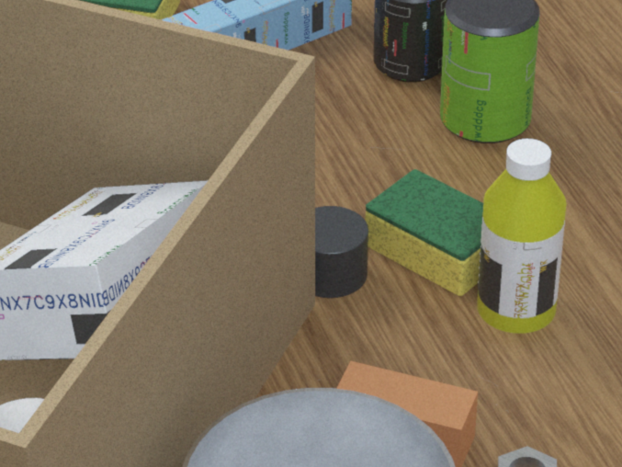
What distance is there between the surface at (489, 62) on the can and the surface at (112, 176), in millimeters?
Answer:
316 mm
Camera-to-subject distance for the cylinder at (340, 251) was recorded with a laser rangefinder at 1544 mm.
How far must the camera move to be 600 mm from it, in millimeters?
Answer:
944 mm
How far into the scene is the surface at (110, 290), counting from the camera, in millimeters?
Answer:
1353 mm
